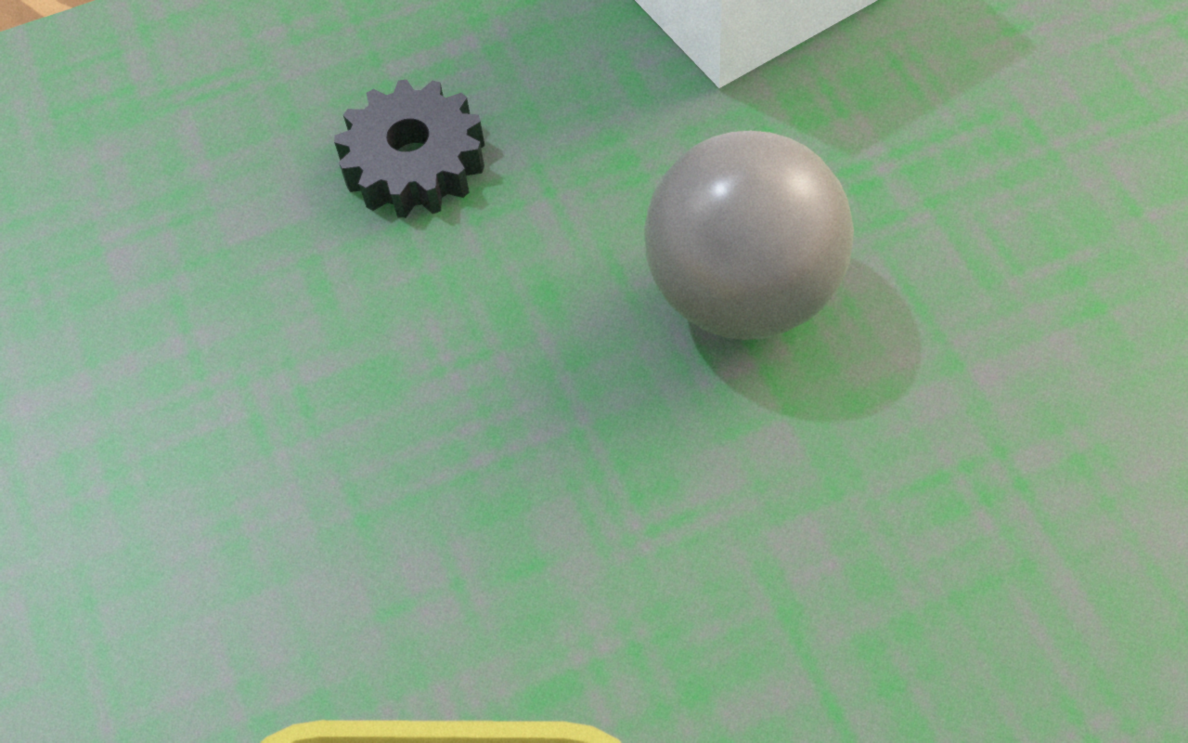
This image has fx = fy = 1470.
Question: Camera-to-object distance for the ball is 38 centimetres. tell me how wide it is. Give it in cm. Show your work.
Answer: Depth ≈ 38.0 cm (given)
Edges: (655, 281), (842, 187)
Apparent size = √((842 − 655)² + (281 − 187)²) = 209 px
Physical size = depth × apparent size ÷ focal length = 38.0 × 209 ÷ 1470 = 5.4 cm
